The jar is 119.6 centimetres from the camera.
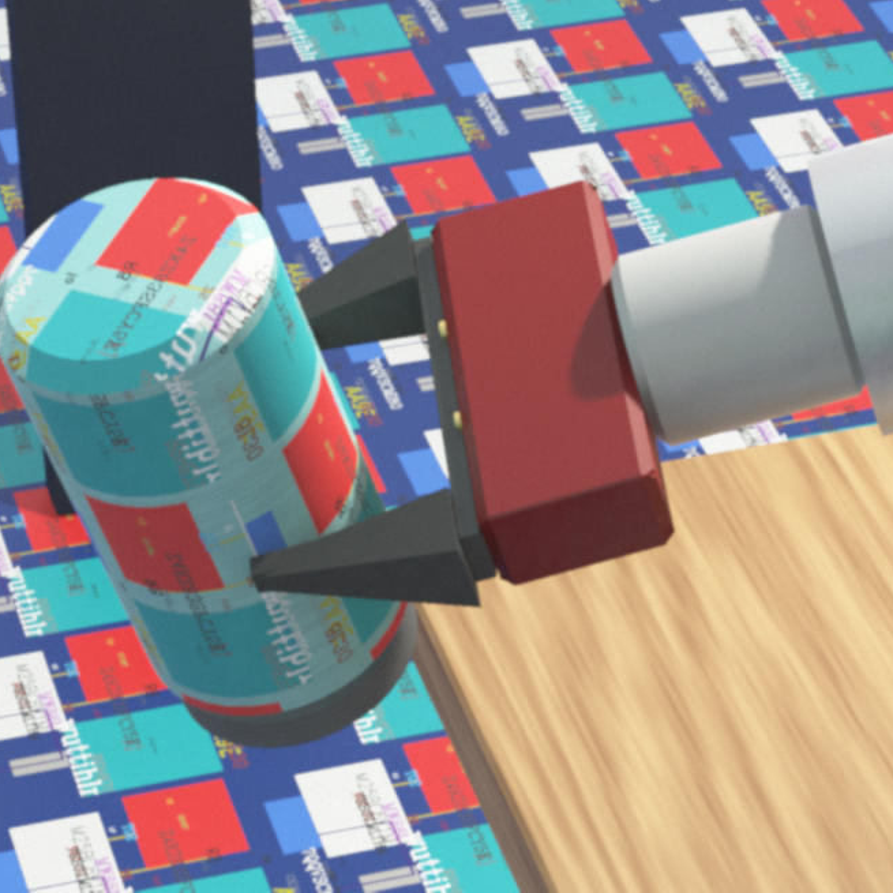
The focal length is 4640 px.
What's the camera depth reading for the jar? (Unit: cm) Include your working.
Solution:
Depth ≈ 119.6 cm (from the question)
So the depth is 119.6 cm.
